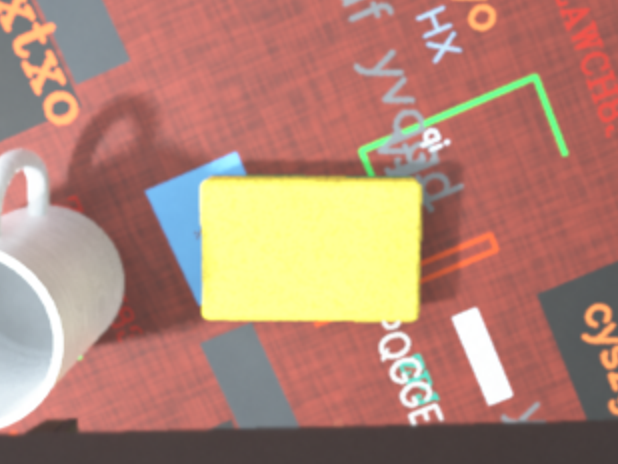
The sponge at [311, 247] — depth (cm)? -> 40.9cm.
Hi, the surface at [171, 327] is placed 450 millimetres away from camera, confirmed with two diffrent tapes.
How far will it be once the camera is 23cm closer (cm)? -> 22cm.
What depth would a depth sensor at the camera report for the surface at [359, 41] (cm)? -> 41.5cm.
